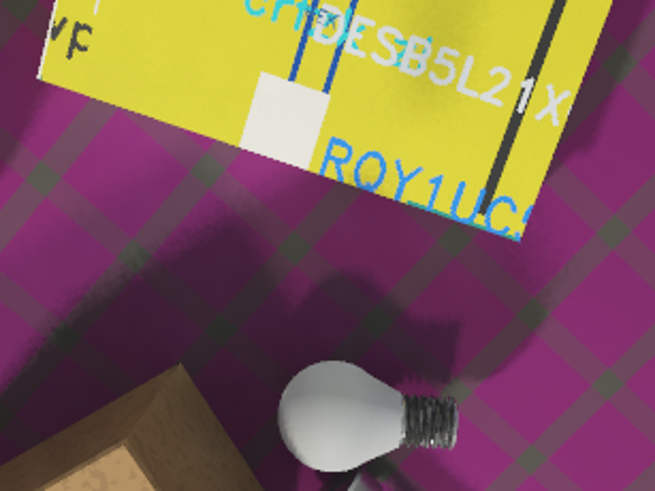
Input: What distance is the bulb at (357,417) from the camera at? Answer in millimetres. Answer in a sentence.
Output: The range from the camera to the bulb at (357,417) is 156 mm.
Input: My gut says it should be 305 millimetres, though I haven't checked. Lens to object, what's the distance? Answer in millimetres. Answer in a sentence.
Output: Relative to the camera, the bulb at (357,417) sits at a depth of 156 mm.
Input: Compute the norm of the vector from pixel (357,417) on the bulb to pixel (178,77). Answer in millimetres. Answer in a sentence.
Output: Going straight from pixel (357,417) on the bulb to pixel (178,77) covers 88 mm.
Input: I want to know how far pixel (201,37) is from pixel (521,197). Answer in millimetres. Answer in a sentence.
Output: In the real scene, pixel (201,37) and pixel (521,197) are separated by 82 mm, point to point.
